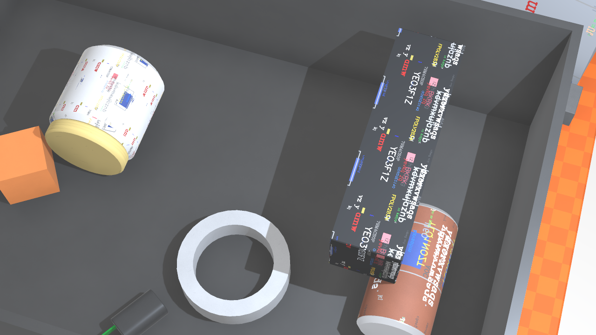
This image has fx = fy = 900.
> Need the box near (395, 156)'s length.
21.9 centimeters
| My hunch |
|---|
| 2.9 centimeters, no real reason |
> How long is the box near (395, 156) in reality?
21.9 centimeters
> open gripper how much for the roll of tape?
10.6 centimeters
